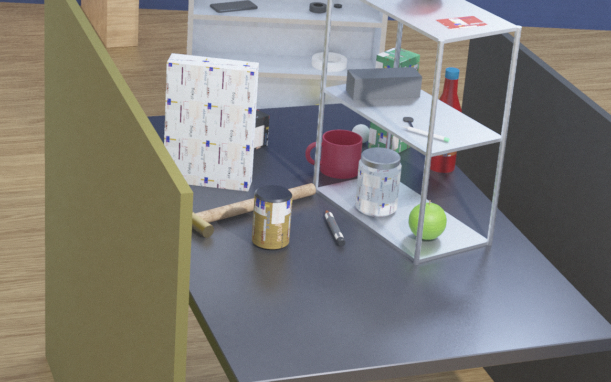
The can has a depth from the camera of 3.06 meters.
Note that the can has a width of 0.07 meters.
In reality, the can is 0.07 meters wide.
